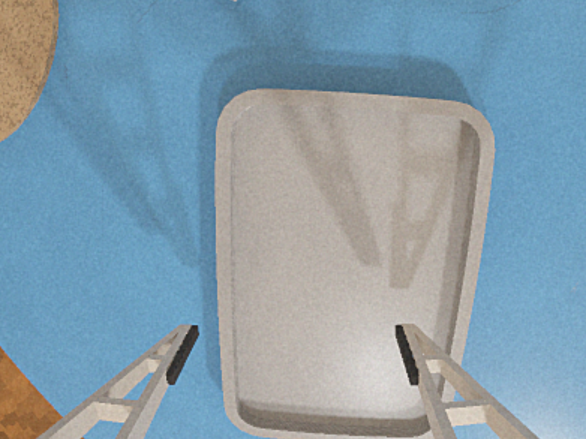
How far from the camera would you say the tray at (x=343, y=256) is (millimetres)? 169
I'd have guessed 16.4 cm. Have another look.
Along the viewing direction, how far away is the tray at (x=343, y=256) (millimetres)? 169
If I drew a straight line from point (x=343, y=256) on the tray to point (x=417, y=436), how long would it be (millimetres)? 85
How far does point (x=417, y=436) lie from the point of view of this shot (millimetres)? 179
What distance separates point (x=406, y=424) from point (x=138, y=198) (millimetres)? 145
